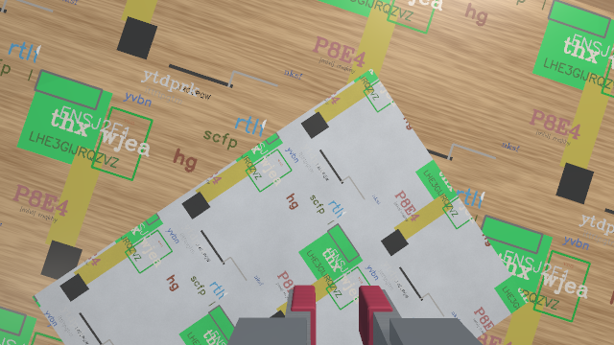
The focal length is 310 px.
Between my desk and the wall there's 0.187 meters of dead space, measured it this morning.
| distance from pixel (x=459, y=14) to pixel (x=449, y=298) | 0.212 meters. |
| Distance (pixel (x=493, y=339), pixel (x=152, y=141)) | 0.292 meters. |
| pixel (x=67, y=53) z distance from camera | 0.227 meters. |
